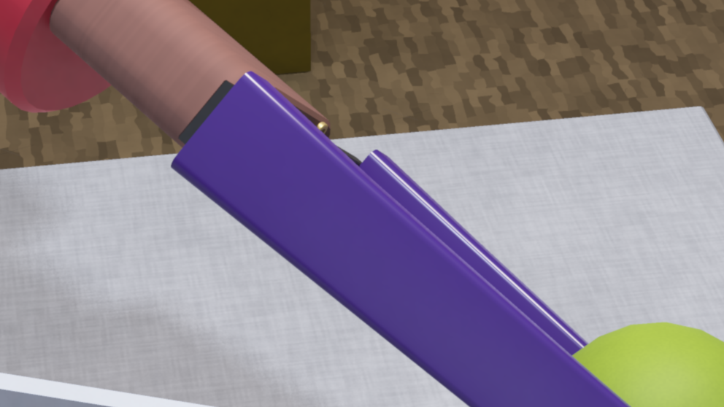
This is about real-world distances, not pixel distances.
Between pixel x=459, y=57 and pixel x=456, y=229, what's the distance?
roughly 176.9 cm
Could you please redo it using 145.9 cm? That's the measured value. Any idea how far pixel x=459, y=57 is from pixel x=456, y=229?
145.9 cm
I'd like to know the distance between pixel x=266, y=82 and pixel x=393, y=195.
roughly 8.3 cm
